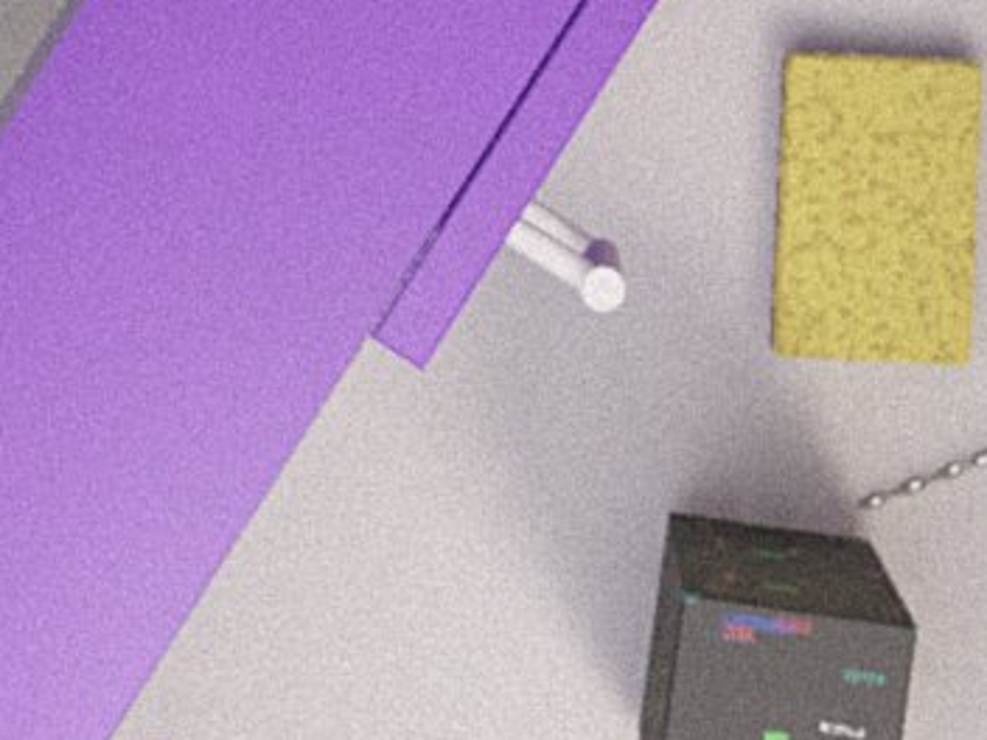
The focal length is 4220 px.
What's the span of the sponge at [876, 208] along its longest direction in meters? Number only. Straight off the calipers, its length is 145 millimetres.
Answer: 0.145
